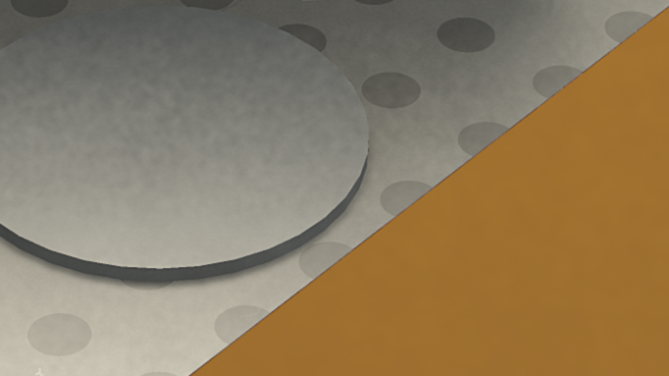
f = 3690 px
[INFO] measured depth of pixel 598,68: 148.9 cm
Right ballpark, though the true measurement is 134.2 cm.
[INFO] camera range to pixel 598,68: 134.2 cm
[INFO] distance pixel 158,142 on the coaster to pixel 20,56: 4.3 cm
